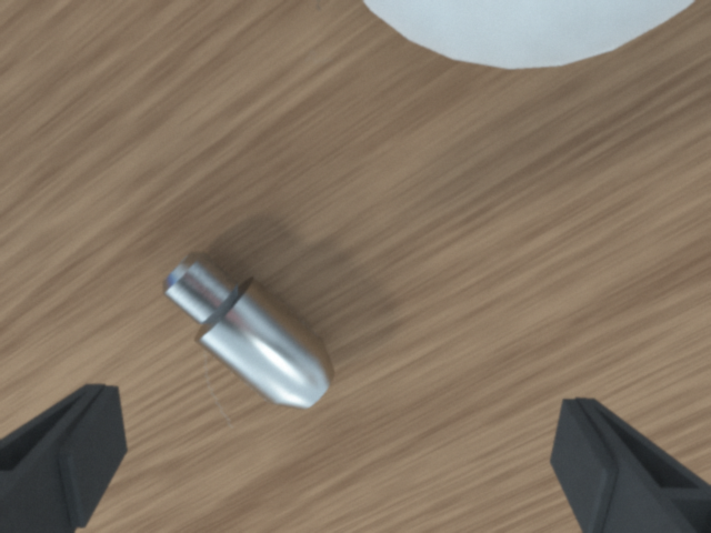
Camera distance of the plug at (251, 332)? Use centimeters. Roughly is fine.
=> 12 cm
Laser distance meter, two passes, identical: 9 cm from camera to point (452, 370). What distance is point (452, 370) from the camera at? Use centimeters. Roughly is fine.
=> 9 cm
